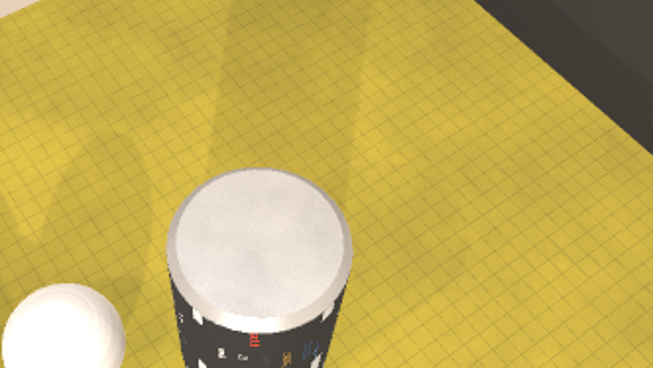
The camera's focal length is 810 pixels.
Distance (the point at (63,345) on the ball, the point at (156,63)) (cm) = 21
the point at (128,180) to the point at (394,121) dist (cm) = 16
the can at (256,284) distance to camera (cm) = 31
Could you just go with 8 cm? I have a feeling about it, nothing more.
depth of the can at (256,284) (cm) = 31
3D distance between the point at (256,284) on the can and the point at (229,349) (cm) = 3
